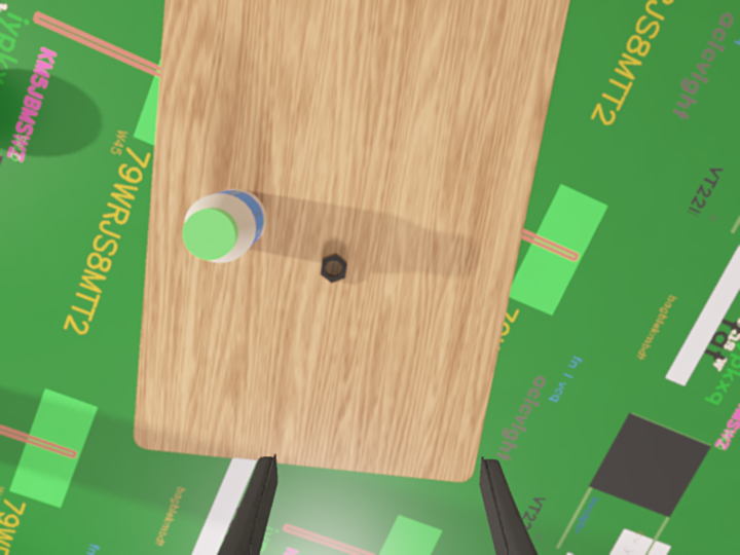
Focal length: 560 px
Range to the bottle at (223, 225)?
324 millimeters
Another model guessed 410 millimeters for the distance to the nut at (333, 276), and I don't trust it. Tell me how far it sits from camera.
423 millimeters
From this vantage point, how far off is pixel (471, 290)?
440 millimeters
